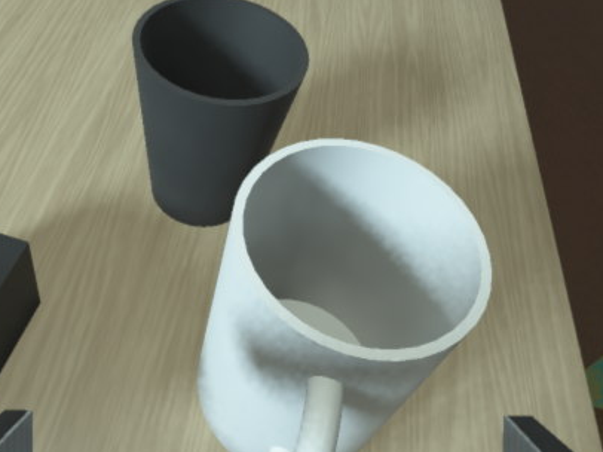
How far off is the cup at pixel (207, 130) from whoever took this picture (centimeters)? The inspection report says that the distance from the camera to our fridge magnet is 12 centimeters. Maybe 23 centimeters.
